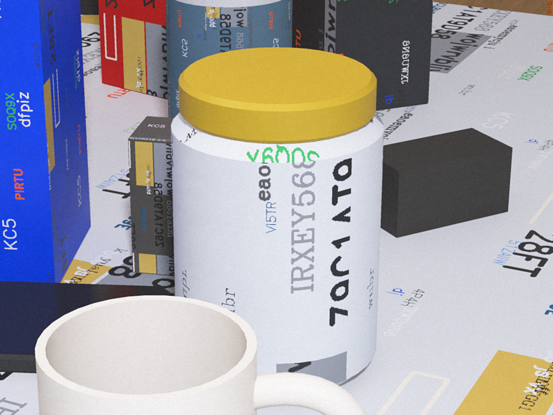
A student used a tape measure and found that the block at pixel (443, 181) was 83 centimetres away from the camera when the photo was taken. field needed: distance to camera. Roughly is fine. 83 centimetres
